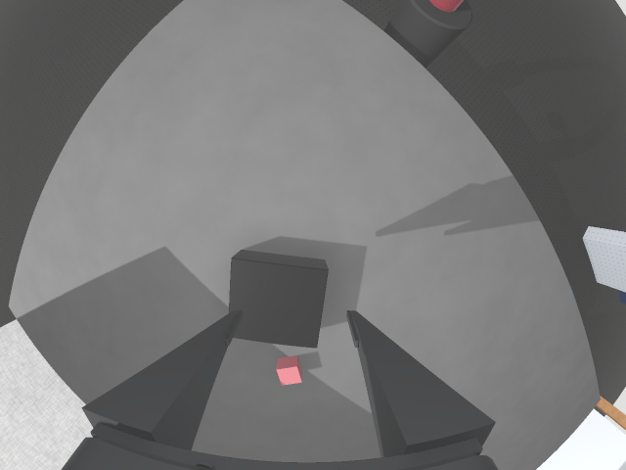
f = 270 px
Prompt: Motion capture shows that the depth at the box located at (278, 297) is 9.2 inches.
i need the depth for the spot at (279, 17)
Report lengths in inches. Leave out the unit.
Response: 9.3

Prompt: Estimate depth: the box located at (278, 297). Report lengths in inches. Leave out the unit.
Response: 9.2

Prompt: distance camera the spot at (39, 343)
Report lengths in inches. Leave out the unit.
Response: 10.9

